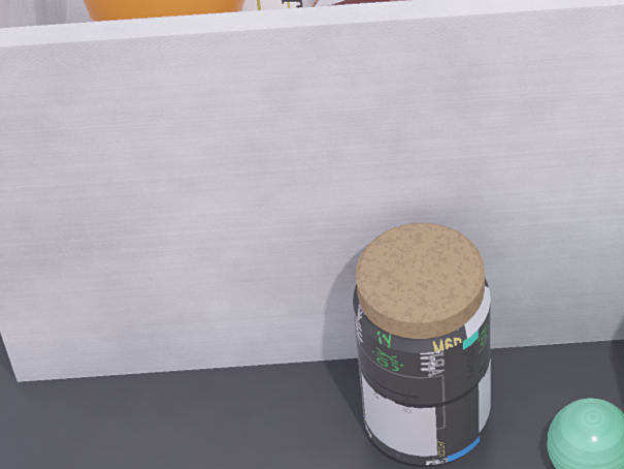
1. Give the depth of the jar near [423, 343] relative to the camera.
Approximately 788 mm.
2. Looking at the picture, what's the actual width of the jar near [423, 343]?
Just about 58 mm.
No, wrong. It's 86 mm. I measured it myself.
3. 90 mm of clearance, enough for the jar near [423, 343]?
yes
